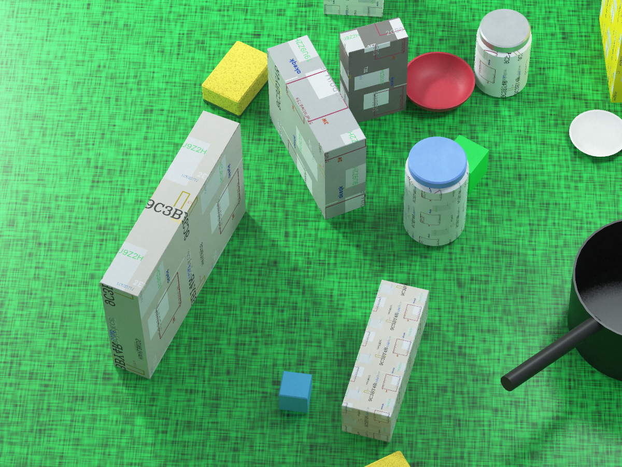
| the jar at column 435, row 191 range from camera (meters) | 2.93 |
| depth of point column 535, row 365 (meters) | 2.77 |
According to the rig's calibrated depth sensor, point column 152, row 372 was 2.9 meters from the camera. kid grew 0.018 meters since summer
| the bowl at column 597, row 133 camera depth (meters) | 3.12 |
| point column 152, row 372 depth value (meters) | 2.9 |
